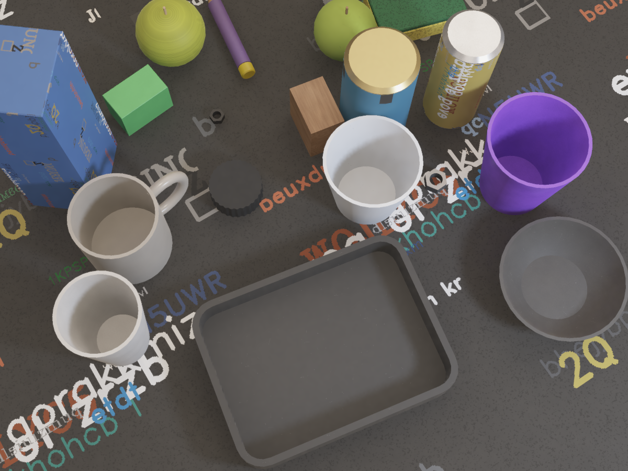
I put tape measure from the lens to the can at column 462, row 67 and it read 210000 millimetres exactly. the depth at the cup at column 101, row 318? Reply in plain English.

It's roughly 768 millimetres from the lens.

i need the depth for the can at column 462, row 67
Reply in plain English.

Roughly 732 millimetres. The 210000 millimetres figure must have the wrong number or unit.

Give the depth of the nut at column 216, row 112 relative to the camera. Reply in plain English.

About 845 millimetres from the camera.

